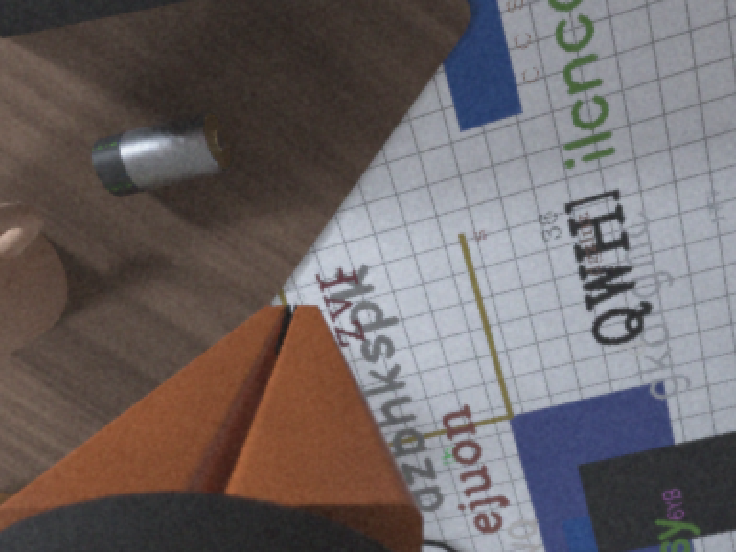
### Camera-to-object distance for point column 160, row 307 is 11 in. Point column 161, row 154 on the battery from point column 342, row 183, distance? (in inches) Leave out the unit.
3

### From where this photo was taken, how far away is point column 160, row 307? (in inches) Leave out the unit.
11

